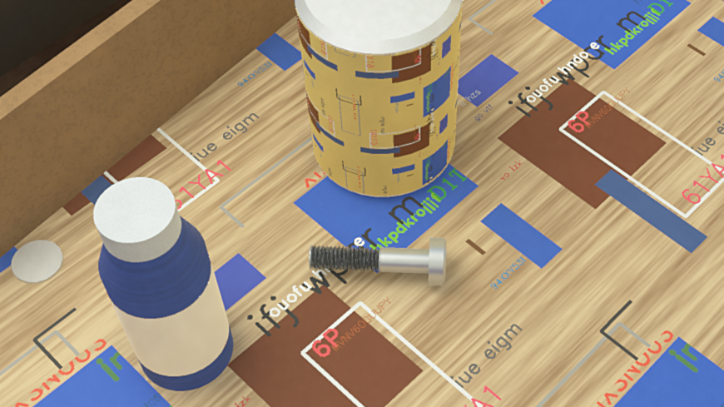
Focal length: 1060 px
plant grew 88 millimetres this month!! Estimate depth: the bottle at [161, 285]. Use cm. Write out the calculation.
Real span ≈ 4.1 cm
Opposite edges: (110, 299), (212, 268)
Span in the image = √((212 − 110)² + (299 − 268)²) = 107 px
Distance from the camera = focal length × real span / span in the image = 1060 × 4.1 / 107 = 40.6 cm
